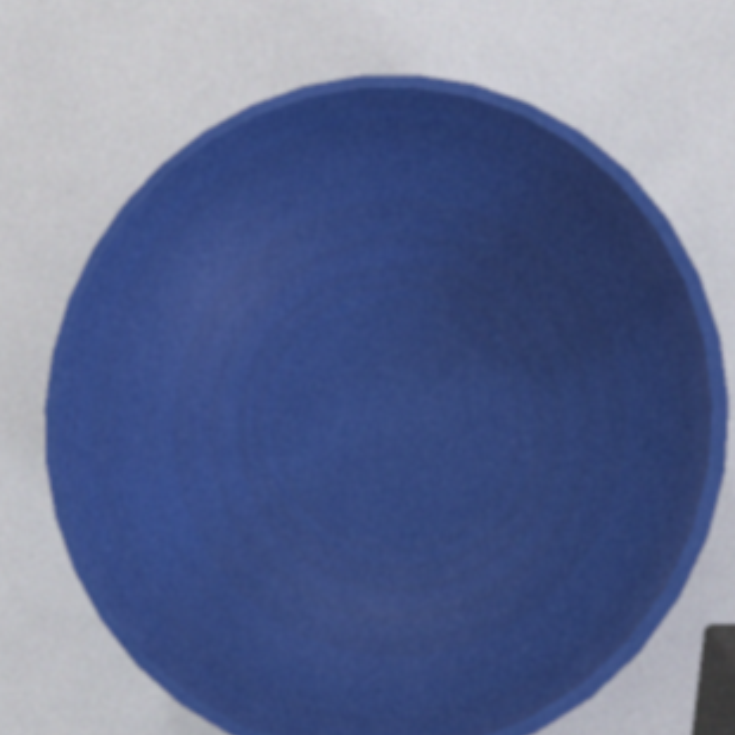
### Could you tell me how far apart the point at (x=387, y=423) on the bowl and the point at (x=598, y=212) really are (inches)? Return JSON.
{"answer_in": 2.9}

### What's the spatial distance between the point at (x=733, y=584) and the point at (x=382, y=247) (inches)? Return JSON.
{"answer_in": 4.5}

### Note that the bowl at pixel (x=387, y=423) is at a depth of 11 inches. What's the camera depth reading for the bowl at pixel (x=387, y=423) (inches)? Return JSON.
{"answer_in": 11}

